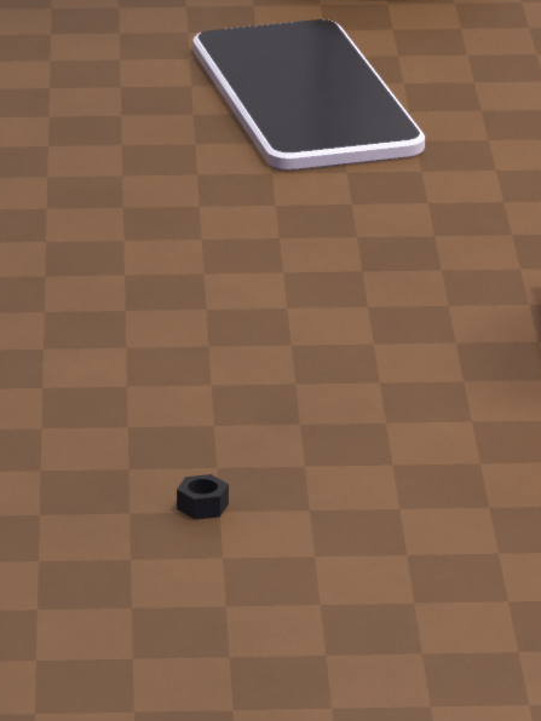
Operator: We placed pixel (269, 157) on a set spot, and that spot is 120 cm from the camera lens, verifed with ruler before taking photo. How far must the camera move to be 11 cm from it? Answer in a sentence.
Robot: That would be 109 cm.
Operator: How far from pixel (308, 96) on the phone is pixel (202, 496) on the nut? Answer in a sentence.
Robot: I get 28.7 cm.
